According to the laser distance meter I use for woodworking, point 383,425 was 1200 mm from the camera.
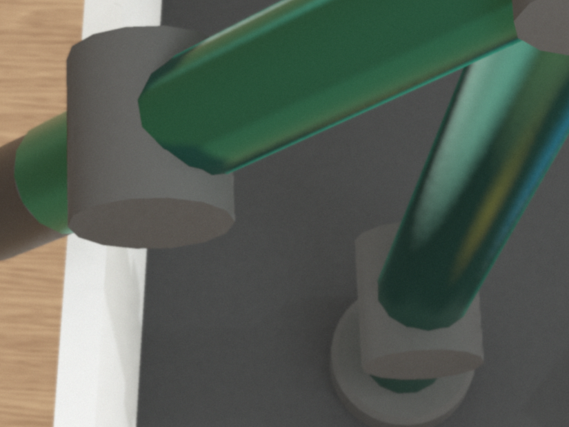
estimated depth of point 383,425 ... 1200 mm
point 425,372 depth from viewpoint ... 1105 mm
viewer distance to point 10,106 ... 2043 mm
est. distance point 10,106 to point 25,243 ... 1186 mm
